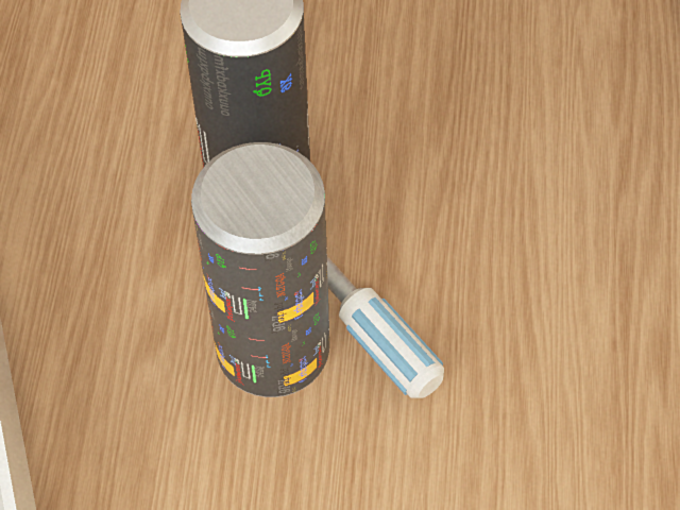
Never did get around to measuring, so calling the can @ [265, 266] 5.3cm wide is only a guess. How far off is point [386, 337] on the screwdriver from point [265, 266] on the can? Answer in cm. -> 11.3
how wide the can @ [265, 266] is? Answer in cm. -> 5.1
